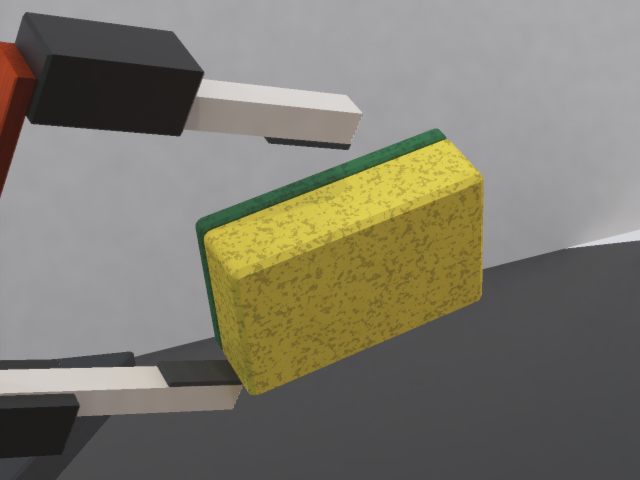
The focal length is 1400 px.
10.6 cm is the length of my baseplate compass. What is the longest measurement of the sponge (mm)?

97 mm

